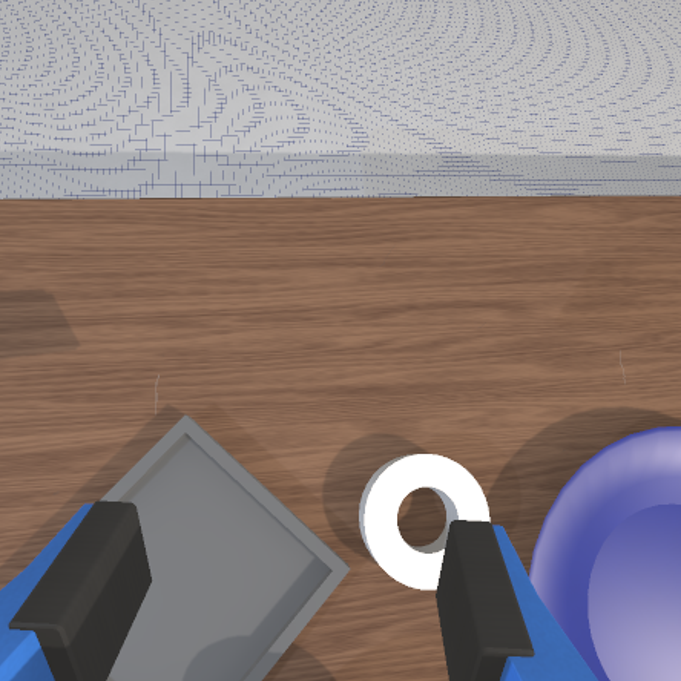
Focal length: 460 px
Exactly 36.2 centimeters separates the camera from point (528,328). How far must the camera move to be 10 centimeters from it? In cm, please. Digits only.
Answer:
26.2
